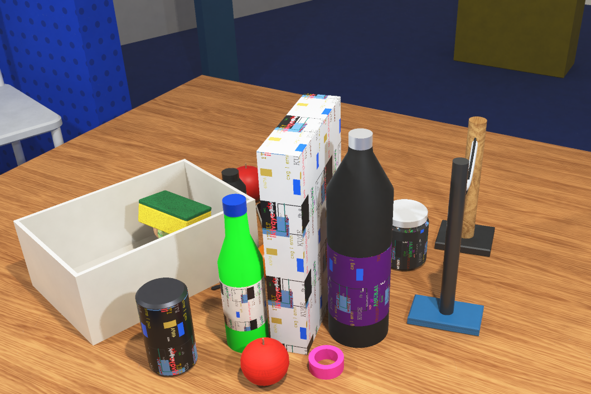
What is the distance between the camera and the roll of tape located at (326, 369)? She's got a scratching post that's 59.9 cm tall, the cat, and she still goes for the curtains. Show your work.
Actual size ≈ 4.6 cm
Edges: (309, 362), (343, 362)
Size in the image = 343 - 309 = 34 px
Focal length ≈ 700 px
Depth = focal length · actual size / size in the image = 700 · 4.6 / 34 = 94.7 cm
